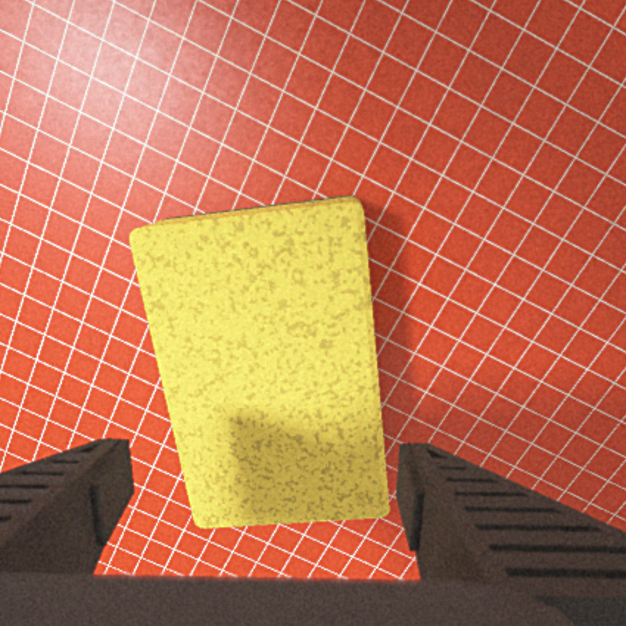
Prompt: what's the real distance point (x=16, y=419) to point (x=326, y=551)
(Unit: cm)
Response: Around 13.5 centimeters

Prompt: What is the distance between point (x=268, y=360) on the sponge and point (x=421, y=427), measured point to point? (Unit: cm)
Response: Around 7.2 centimeters

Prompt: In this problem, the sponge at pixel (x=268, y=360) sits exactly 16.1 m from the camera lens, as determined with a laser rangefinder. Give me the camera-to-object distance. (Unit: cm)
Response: It looks closer to 16.1 centimeters, so I'd double-check that 16.1 m.

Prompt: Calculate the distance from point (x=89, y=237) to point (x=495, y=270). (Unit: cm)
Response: Around 13.8 centimeters

